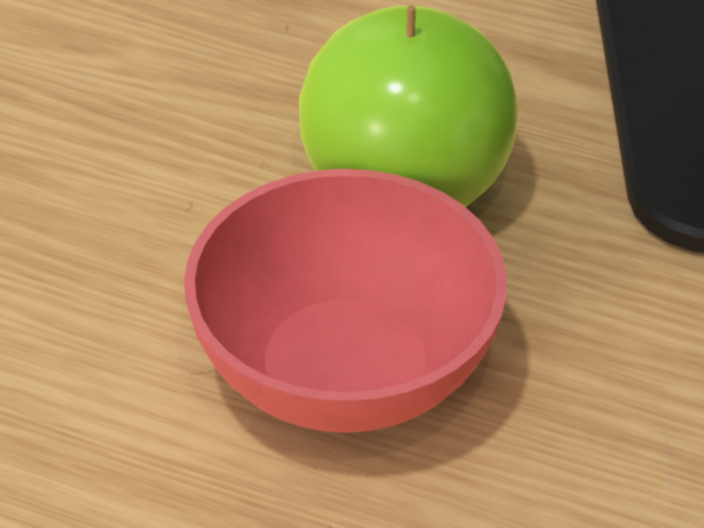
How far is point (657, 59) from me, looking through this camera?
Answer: 26.3 inches
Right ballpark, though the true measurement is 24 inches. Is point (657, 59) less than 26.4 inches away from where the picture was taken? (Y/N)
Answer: Y
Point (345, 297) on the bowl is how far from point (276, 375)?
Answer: 1.3 inches
